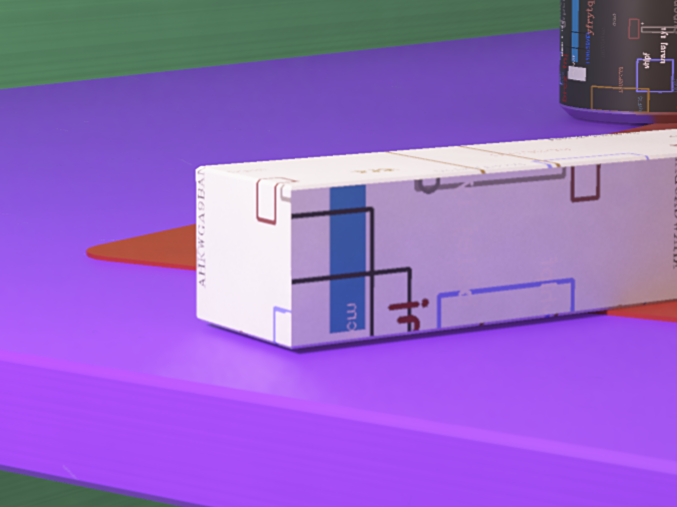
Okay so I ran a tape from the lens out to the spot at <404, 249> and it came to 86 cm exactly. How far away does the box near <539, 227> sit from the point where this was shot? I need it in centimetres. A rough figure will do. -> around 89 cm
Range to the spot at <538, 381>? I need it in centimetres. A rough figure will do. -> around 80 cm
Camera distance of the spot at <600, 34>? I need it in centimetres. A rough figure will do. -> around 148 cm
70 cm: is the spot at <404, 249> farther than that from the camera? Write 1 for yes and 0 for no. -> 1
